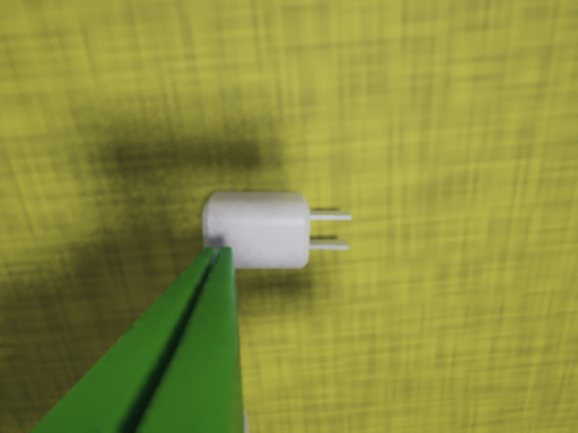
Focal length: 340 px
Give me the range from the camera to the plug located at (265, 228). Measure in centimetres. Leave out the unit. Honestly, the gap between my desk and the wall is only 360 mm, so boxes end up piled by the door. 12.4
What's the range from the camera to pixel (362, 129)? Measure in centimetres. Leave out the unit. 14.1
